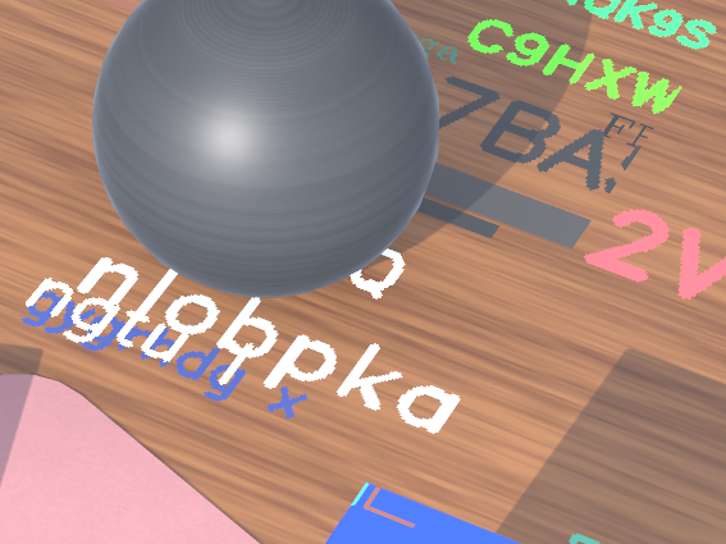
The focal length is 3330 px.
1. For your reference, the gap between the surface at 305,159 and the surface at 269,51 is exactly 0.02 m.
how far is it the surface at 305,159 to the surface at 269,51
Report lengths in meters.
0.02
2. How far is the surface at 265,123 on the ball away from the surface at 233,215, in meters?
0.02
